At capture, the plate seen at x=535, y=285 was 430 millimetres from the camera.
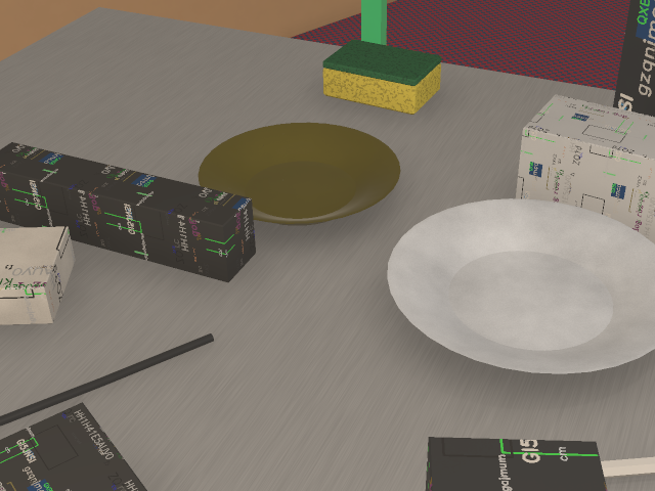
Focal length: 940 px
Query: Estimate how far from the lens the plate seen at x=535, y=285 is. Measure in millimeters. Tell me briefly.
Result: According to the information above, 430 millimetres.
